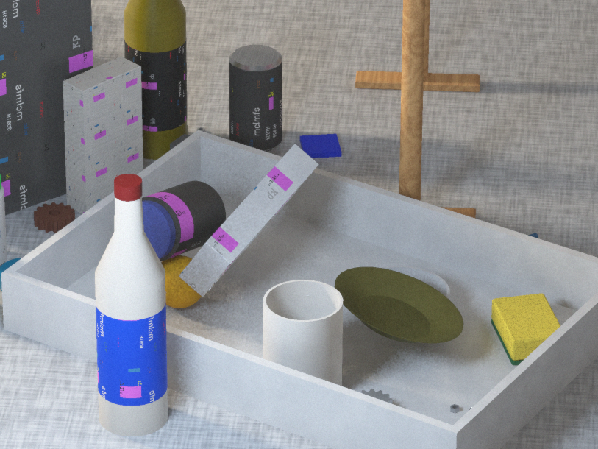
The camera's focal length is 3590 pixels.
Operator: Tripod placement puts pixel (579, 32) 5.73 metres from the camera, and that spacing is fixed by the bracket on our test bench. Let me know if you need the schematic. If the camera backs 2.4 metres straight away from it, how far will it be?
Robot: 8.13 metres
